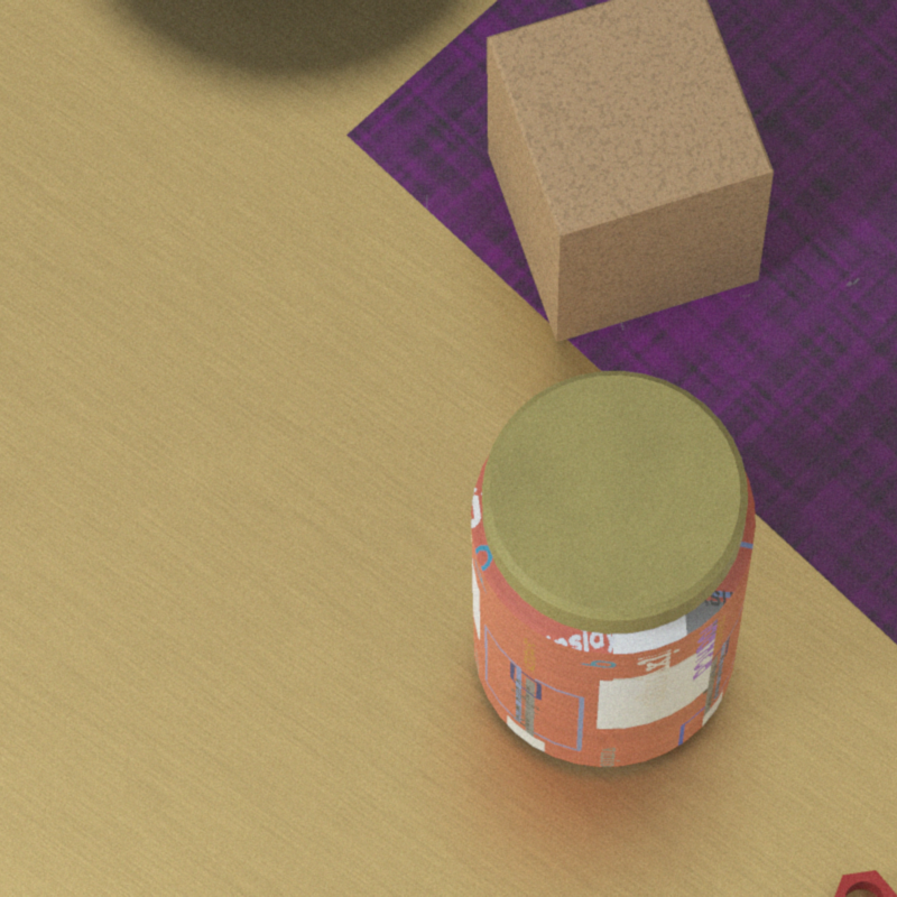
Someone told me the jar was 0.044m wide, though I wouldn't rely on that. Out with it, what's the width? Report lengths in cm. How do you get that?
Distance ≈ 109.3 cm
Endpoints: (472, 569), (748, 569)
Apparent size = 748 - 472 = 276 px
Focal length ≈ 4300 px
True size = distance · apparent size / focal length = 109.3 · 276 / 4300 = 7.0 cm
